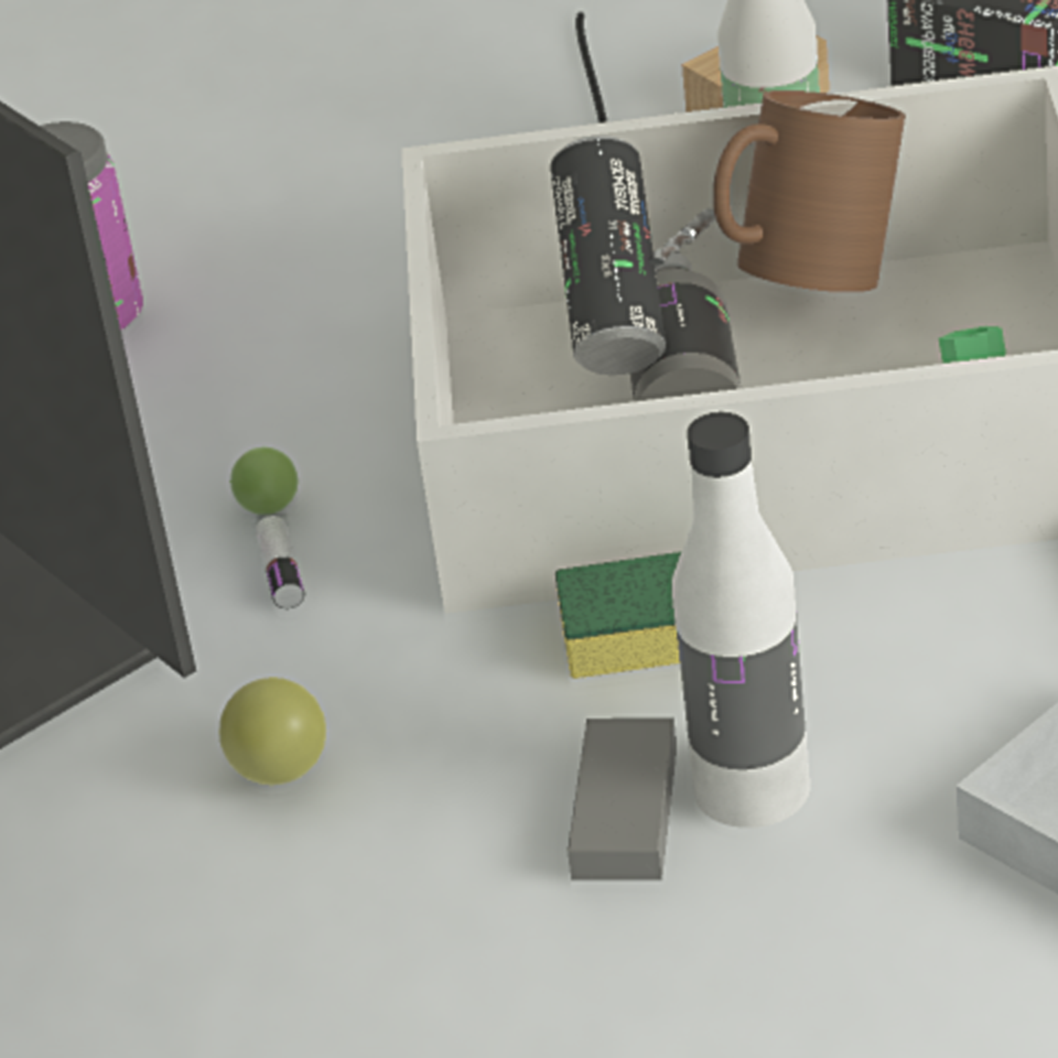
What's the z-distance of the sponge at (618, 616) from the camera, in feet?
6.1 ft
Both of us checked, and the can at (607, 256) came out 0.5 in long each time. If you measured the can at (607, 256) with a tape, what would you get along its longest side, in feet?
About 0.5 ft, going by the photo. Is 0.5 in a typo?
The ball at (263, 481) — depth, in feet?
6.5 ft
